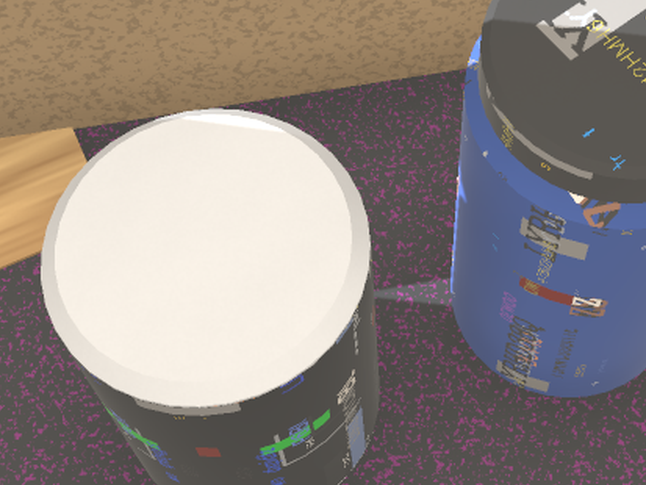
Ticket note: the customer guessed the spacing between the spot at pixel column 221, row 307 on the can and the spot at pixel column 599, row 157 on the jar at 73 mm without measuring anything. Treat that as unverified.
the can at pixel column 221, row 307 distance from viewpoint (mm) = 285
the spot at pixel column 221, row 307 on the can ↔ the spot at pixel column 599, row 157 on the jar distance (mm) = 88
